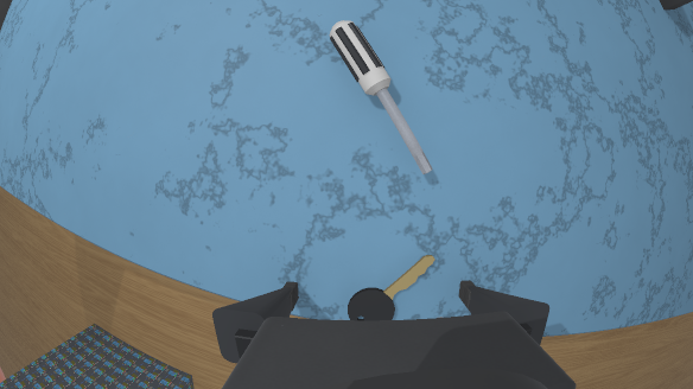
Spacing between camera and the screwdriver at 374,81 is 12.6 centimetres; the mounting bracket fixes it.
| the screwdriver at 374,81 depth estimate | 12.6 centimetres. |
